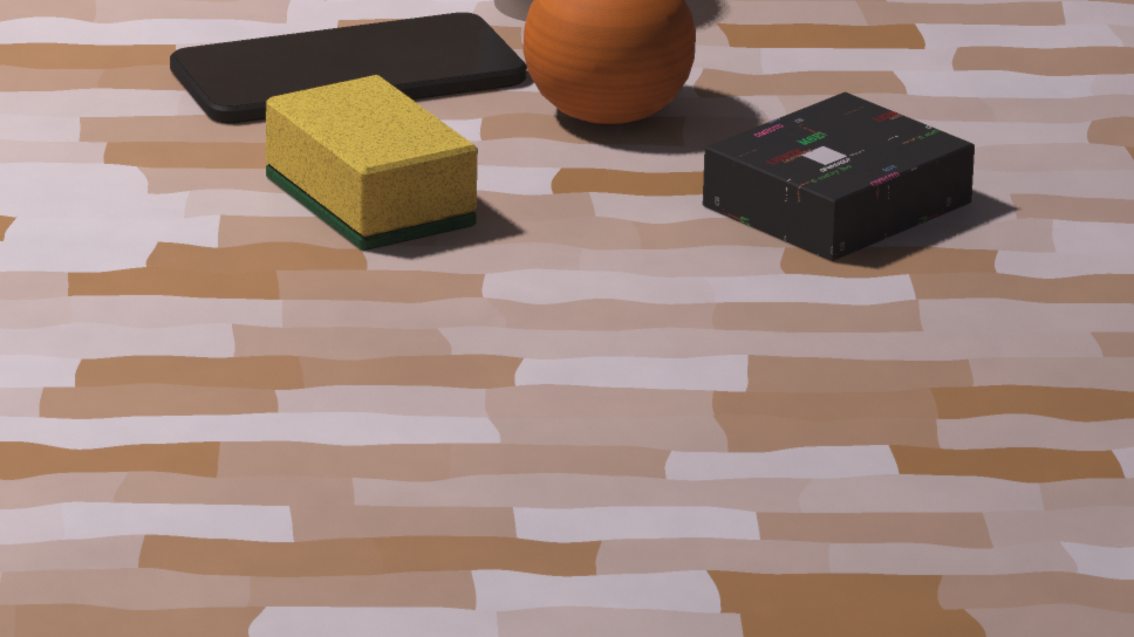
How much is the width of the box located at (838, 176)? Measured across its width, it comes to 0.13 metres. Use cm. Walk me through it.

Actual span ≈ 13.0 cm (from the question)
So the width is 13.0 cm.
